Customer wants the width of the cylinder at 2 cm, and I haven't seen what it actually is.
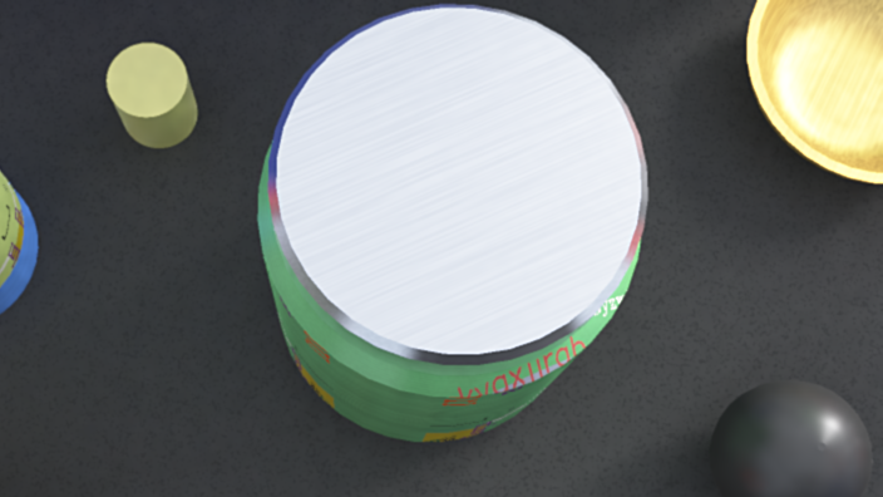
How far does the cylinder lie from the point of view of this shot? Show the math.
Real size ≈ 2.2 cm
Opposite edges: (117, 109), (188, 81)
Size in pixels = √((188 − 117)² + (109 − 81)²) = 76 px
Focal length ≈ 1090 px
Depth = focal length × real size ÷ size in pixels = 1090 × 2.2 ÷ 76 = 31.6 cm
